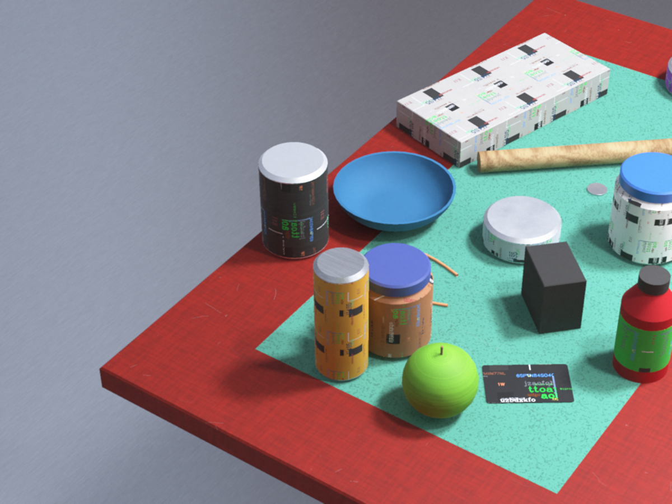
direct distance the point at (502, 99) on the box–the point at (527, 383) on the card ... 46 centimetres
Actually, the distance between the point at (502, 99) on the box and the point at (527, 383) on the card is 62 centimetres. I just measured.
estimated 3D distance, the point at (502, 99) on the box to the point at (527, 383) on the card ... 62 centimetres
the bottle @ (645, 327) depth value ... 190 centimetres
